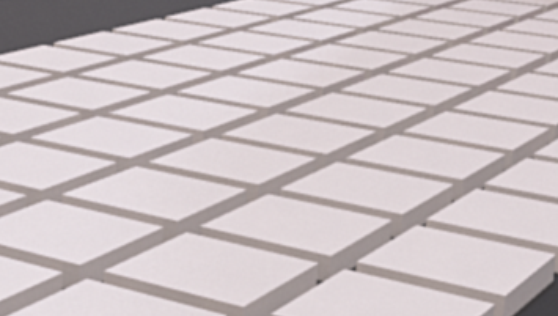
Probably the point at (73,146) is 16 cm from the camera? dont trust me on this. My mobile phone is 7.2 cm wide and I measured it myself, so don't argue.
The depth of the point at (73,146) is 19.3 cm.
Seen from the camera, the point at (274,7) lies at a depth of 31.4 cm.
